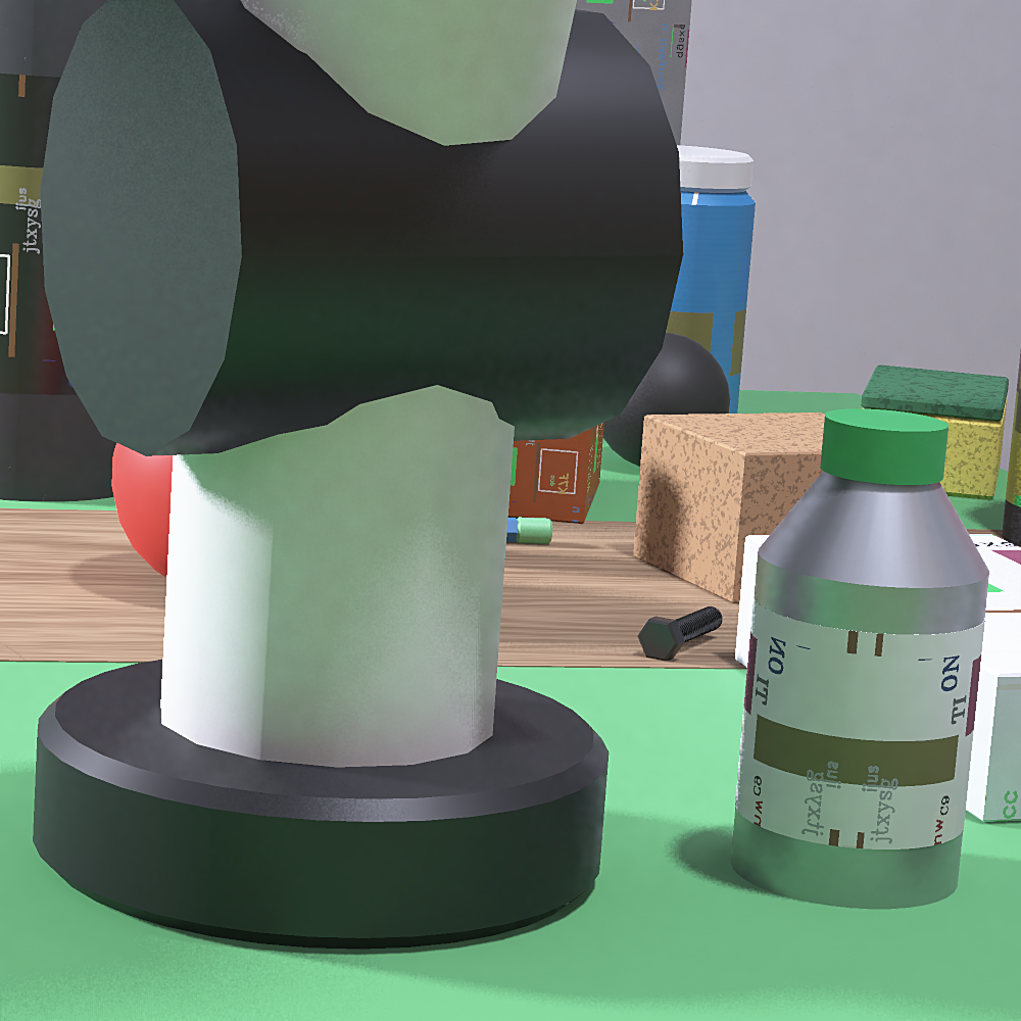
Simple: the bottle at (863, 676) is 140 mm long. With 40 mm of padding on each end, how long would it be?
That would be 220 mm.
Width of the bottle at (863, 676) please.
The true width of the bottle at (863, 676) is 65 mm.
